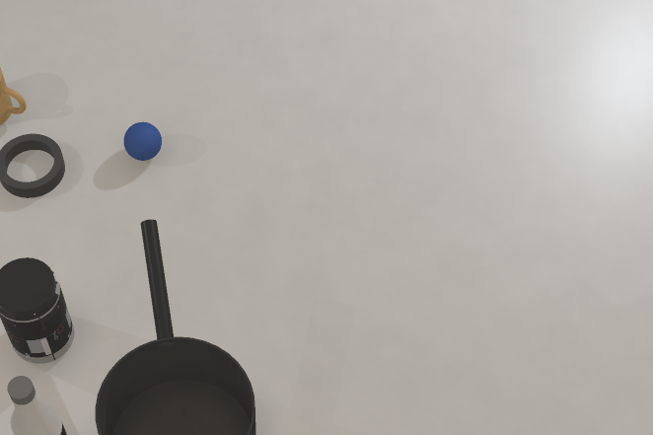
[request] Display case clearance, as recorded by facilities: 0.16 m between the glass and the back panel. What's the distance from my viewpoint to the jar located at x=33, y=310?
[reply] about 1.69 m
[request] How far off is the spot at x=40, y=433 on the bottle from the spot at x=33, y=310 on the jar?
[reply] about 0.18 m
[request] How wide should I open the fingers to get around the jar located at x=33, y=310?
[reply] about 0.08 m
